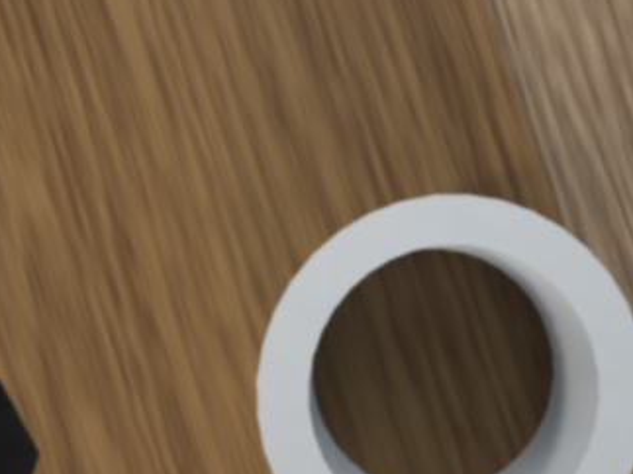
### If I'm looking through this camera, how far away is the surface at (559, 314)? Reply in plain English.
Roughly 9.9 inches.

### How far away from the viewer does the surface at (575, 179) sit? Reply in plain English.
11 inches.

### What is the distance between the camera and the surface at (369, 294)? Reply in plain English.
Around 11 inches.

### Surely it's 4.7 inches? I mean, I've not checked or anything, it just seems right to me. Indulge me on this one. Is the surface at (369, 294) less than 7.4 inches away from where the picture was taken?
no

